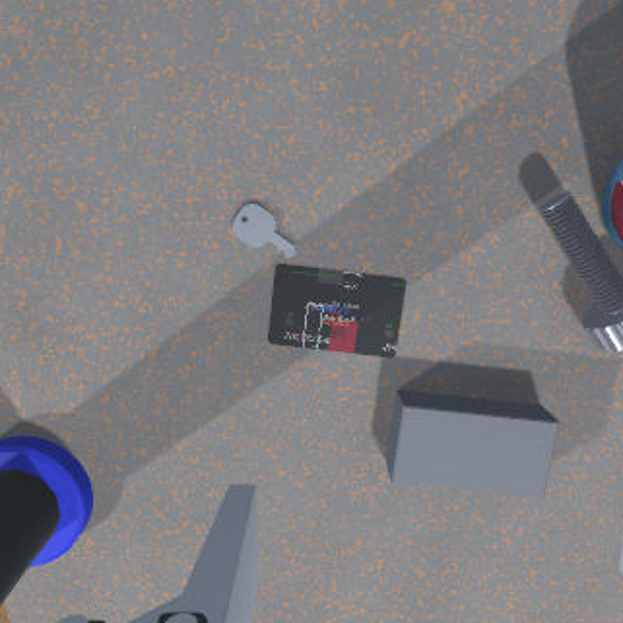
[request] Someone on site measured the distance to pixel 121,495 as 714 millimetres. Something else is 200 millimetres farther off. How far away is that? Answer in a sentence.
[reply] Going by the figure you gave, it's 914 millimetres.
